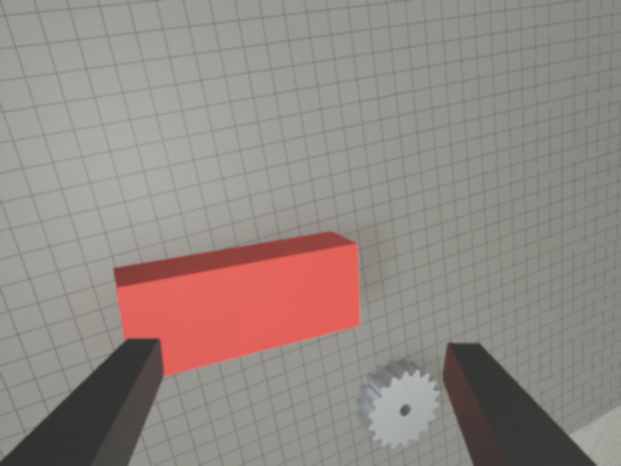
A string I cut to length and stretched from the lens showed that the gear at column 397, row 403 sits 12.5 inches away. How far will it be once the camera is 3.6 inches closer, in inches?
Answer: 8.9
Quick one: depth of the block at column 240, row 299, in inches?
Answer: 9.5
